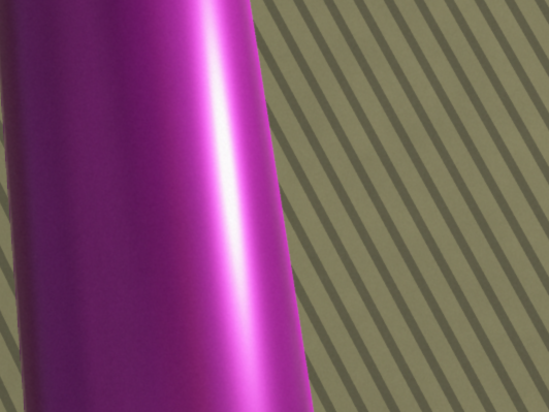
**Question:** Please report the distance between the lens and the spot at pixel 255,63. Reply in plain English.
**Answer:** The spot at pixel 255,63 sits 35.7 centimetres from the camera.

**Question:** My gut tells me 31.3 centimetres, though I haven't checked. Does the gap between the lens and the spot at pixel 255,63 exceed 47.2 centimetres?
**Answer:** No

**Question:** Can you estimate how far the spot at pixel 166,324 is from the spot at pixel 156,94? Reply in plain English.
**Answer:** Going straight from the spot at pixel 156,94 to the spot at pixel 166,324 covers 4.5 centimetres.

